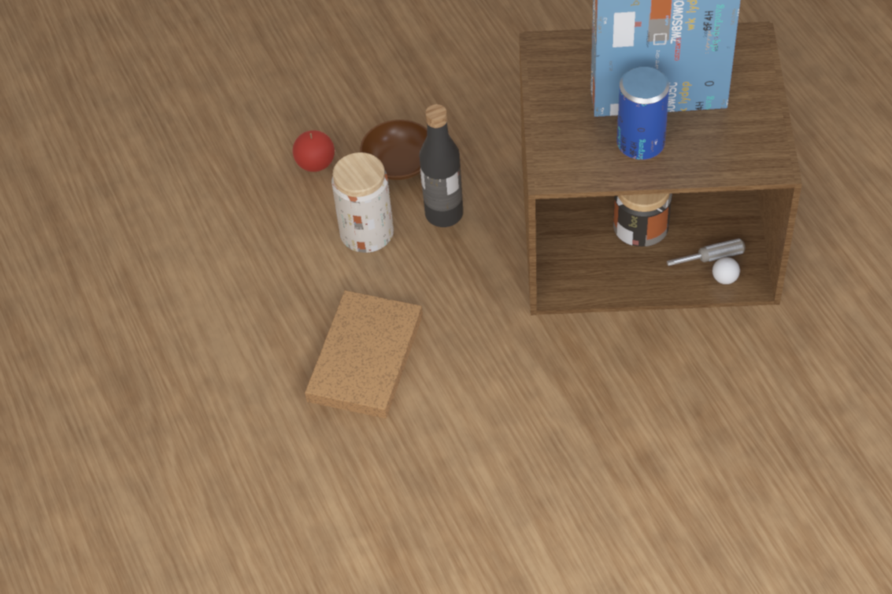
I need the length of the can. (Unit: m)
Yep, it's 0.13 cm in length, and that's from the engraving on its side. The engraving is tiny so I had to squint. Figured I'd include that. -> I think there's been a mix-up: it looks like 0.13 m, not 0.13 cm.
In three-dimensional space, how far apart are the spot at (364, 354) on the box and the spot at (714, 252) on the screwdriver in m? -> 0.54 m.
